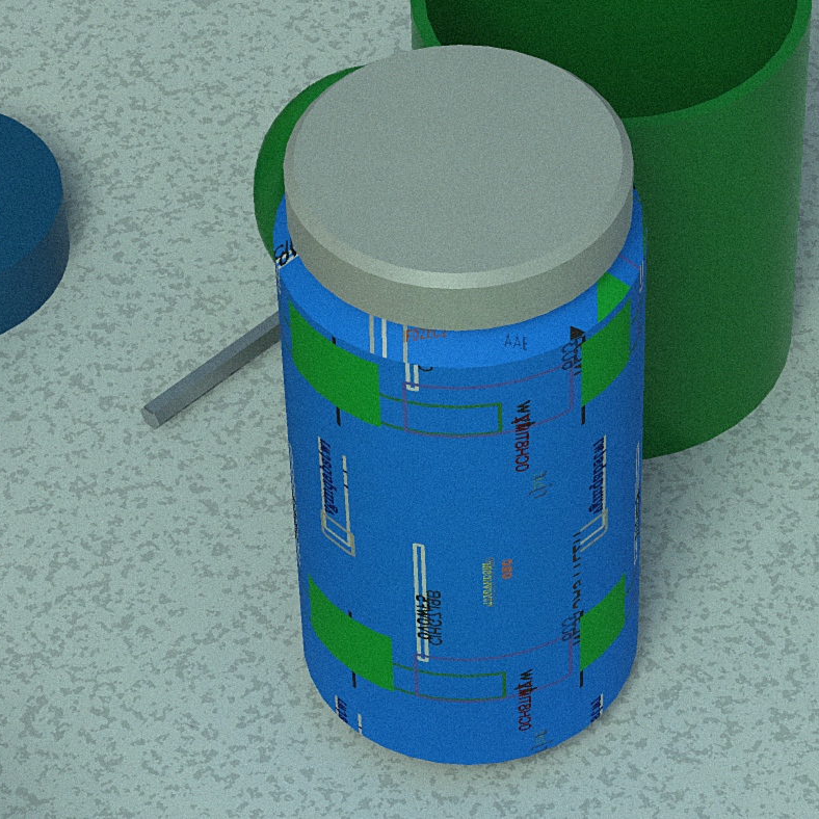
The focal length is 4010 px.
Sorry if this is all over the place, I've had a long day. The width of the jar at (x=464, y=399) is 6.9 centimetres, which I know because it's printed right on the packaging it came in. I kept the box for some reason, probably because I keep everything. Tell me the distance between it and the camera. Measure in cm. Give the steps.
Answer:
Actual size ≈ 6.9 cm (as stated)
Endpoints: (286, 404), (642, 404)
Size in the image = 642 − 286 = 356 px
Depth = focal length × actual size ÷ size in the image = 4010 × 6.9 ÷ 356 = 77.7 cm
